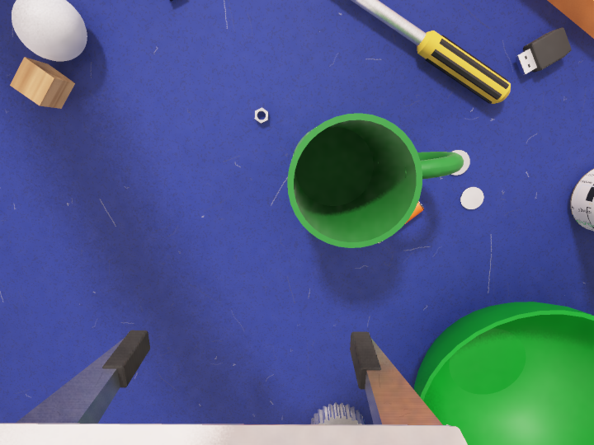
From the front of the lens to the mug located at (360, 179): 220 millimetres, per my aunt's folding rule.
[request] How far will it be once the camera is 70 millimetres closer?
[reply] 150 millimetres
